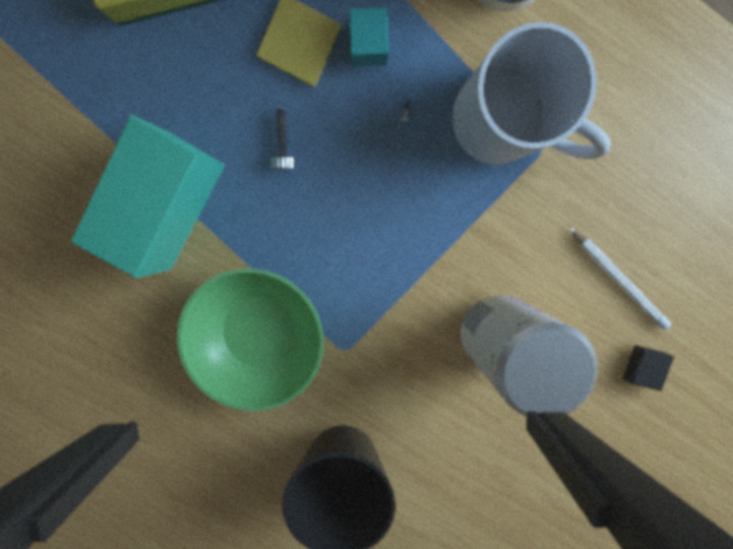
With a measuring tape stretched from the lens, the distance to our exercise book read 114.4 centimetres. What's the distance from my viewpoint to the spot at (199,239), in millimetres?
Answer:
412 mm
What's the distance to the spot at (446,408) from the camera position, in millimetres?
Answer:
430 mm
